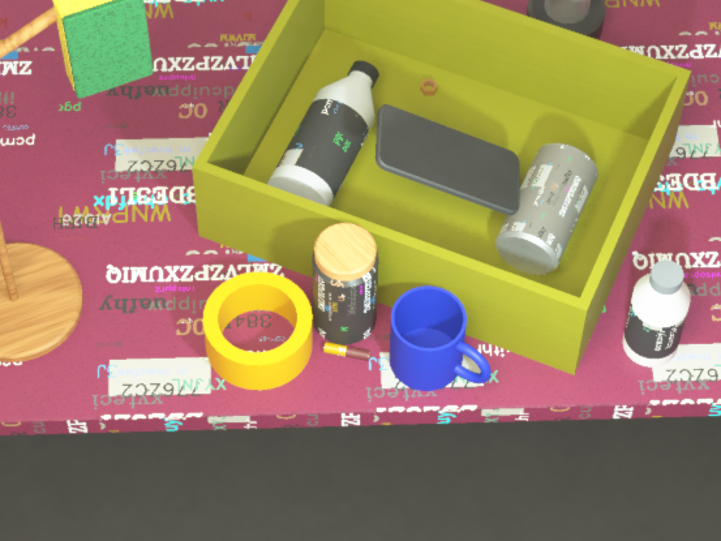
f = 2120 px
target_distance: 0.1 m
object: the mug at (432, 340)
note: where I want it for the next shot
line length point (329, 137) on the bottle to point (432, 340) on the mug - 0.23 m.
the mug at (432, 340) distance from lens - 2.05 m.
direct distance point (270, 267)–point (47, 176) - 0.25 m.
